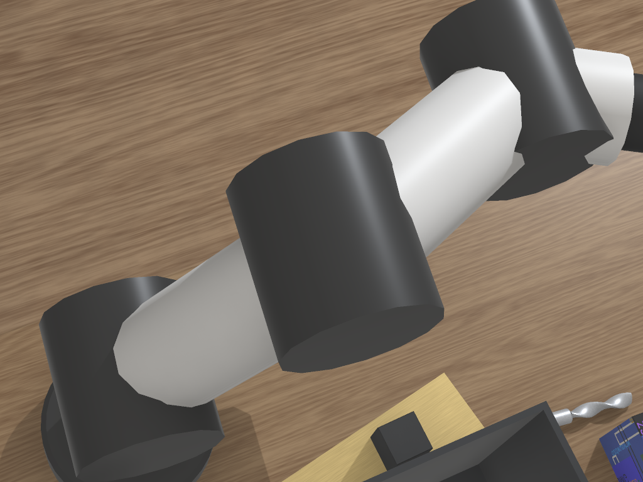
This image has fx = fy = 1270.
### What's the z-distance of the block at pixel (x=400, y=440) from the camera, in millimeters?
965

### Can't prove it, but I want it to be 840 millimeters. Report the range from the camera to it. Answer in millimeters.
965

